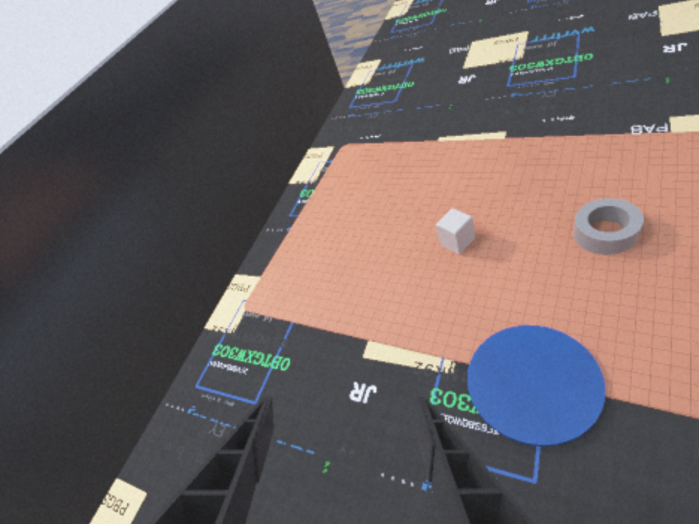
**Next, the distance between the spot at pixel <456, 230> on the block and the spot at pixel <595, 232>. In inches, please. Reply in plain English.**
A string stretched from the spot at pixel <456, 230> on the block to the spot at pixel <595, 232> would measure 4.7 in.

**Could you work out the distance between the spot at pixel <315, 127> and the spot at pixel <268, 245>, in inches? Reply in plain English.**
The spot at pixel <315, 127> and the spot at pixel <268, 245> are 25.5 in apart.

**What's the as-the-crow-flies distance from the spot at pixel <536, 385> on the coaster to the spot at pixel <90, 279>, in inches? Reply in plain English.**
Measured in 3D, the distance from the spot at pixel <536, 385> on the coaster to the spot at pixel <90, 279> is 23.6 in.

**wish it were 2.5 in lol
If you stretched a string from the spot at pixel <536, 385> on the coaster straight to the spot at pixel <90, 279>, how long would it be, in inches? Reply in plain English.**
A string stretched from the spot at pixel <536, 385> on the coaster to the spot at pixel <90, 279> would measure 23.6 in.

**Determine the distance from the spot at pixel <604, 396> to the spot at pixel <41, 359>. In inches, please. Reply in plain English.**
Measured point to point, the spot at pixel <604, 396> and the spot at pixel <41, 359> are 25.6 in apart.

